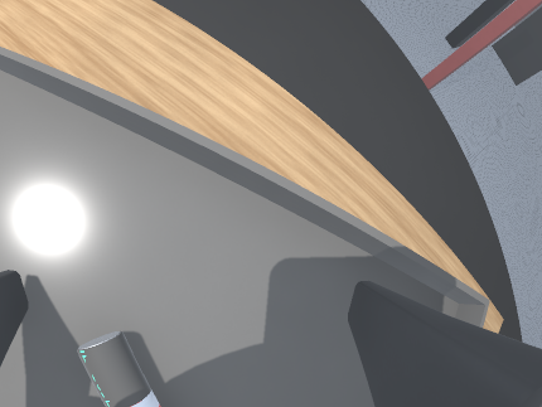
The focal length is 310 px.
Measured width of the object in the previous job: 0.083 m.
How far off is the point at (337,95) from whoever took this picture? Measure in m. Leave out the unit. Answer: 0.119
